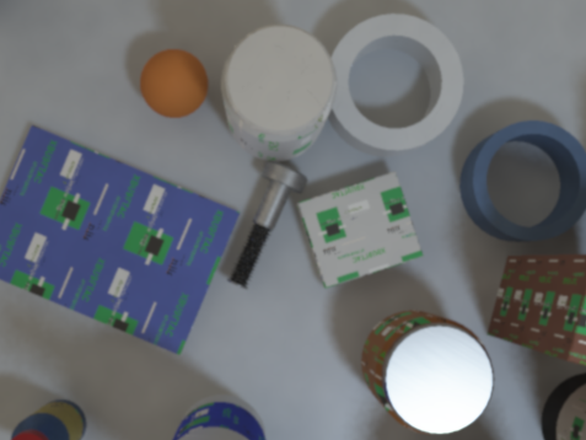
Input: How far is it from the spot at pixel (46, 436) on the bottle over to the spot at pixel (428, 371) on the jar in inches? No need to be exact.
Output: 11 inches
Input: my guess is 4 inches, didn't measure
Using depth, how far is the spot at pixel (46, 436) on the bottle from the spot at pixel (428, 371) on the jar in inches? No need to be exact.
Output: 11 inches
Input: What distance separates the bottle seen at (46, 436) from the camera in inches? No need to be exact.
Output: 26 inches
